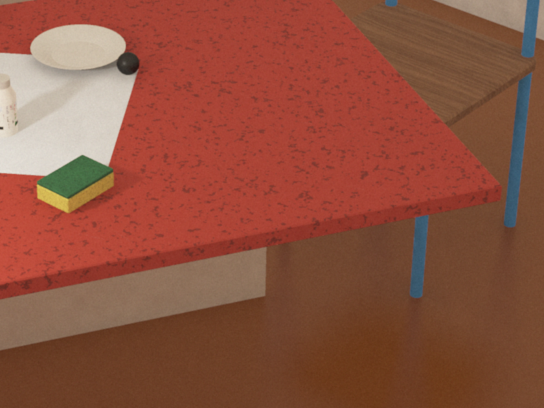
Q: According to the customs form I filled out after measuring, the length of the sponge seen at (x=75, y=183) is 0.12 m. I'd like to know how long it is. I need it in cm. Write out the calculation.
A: True span = 12.0 cm (as stated)
There's nothing to calculate: the length is 12.0 cm.
